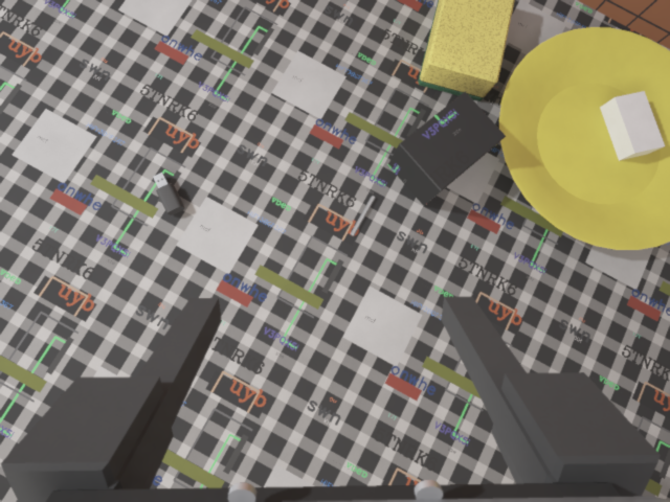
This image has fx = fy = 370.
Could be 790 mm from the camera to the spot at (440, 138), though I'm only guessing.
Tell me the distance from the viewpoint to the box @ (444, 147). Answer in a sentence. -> The z-distance from the camera to the box @ (444, 147) is 287 mm.
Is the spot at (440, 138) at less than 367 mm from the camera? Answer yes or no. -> yes
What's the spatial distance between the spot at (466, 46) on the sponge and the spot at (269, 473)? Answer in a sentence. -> The spot at (466, 46) on the sponge and the spot at (269, 473) are 384 mm apart.
